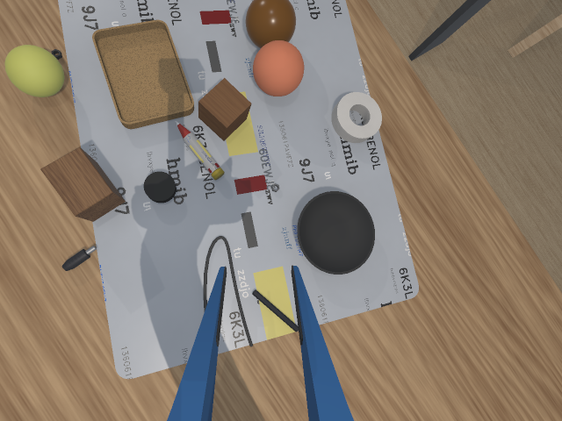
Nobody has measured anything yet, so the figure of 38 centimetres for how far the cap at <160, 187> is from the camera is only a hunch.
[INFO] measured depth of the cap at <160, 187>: 35.9 centimetres
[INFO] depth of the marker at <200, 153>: 37.7 centimetres
